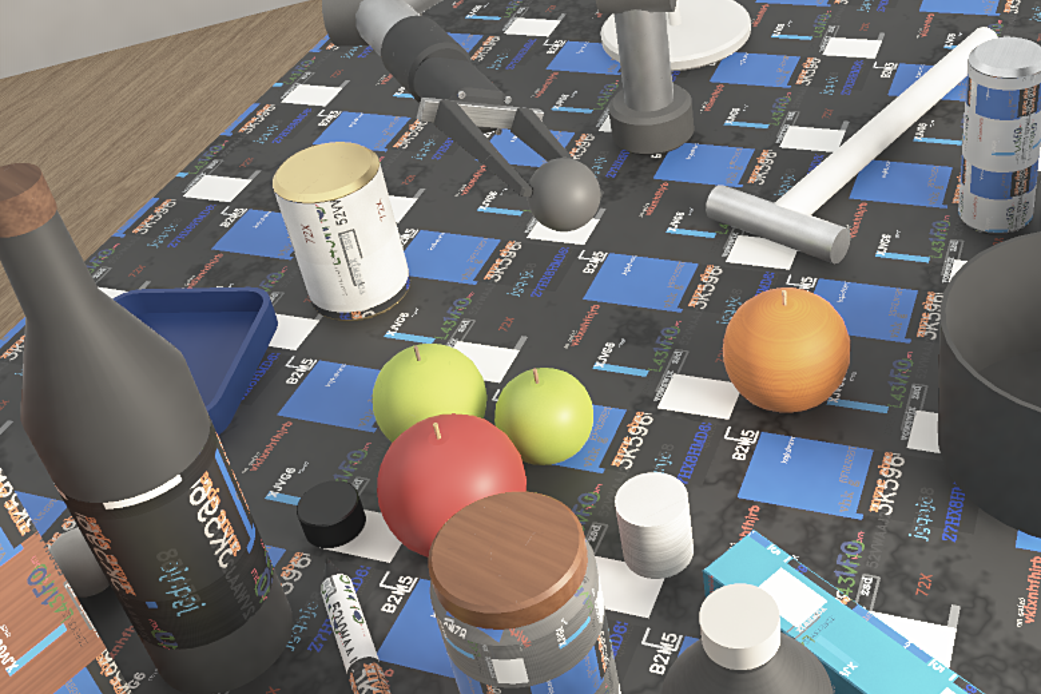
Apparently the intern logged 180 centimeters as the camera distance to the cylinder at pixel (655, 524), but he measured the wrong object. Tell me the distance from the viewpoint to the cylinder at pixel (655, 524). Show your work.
Real span ≈ 3.9 cm
Edge pixels: (620, 531), (690, 519)
Apparent span = sqrt((690 - 620)^2 + (531 - 519)^2) = 71 px
Focal length ≈ 1290 px
Distance from the camera = focal length * real span / apparent span = 1290 * 3.9 / 71 = 70.9 cm
